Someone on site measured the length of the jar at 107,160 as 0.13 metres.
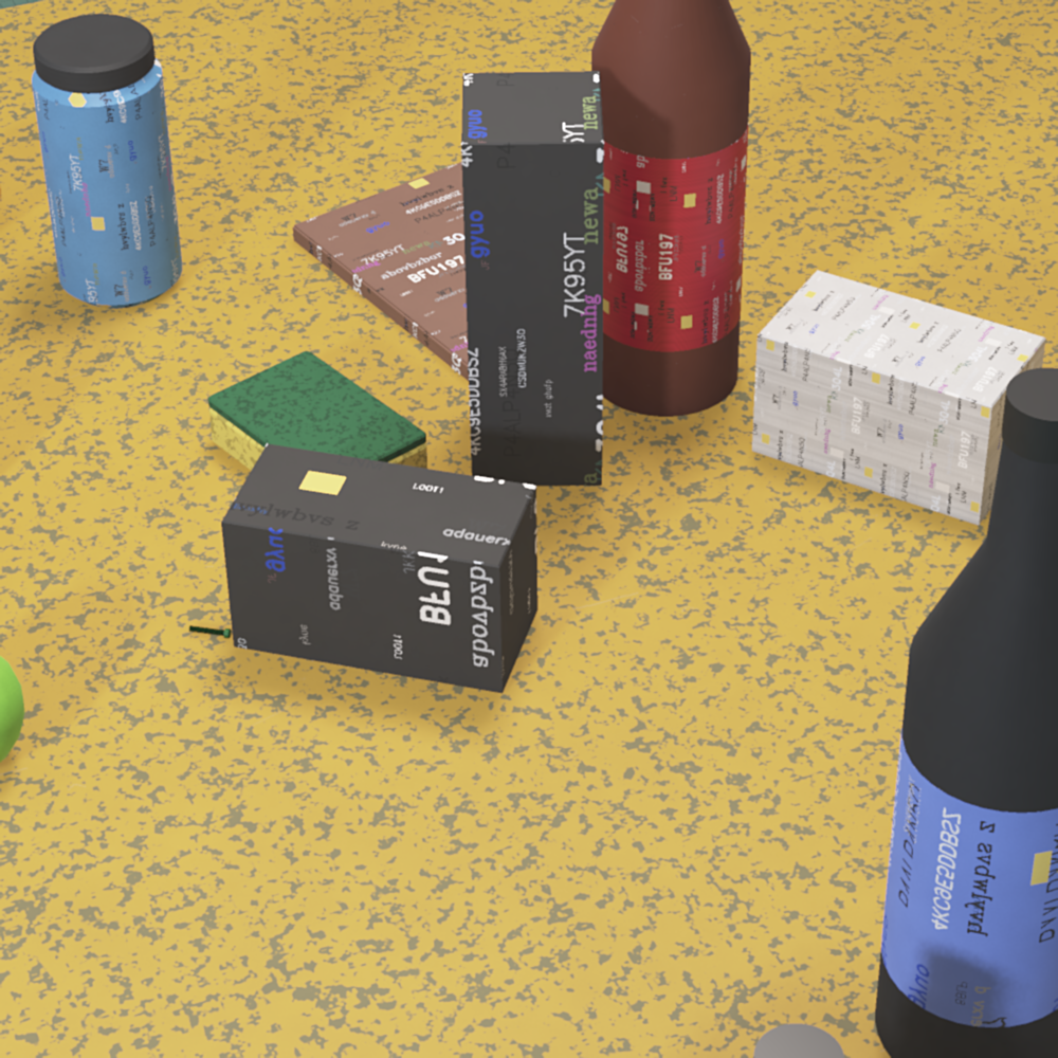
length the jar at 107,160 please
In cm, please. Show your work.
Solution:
Real size = 13.0 cm (from the question)
Answer: 13.0 cm
